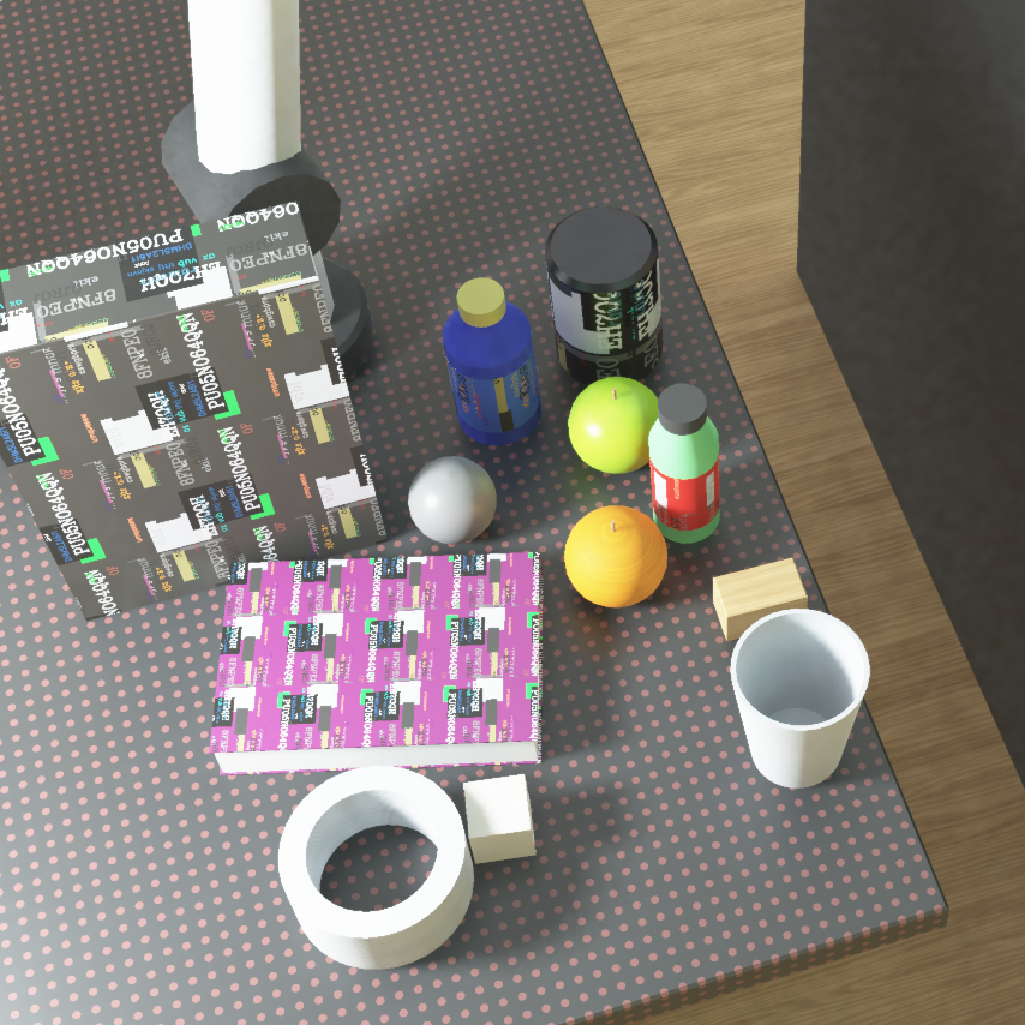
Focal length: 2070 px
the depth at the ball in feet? around 4.3 ft
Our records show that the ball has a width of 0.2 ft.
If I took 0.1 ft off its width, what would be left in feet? 0.1 ft
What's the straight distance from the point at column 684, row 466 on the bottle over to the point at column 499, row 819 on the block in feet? around 0.9 ft
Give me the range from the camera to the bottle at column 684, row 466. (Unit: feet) around 4.6 ft
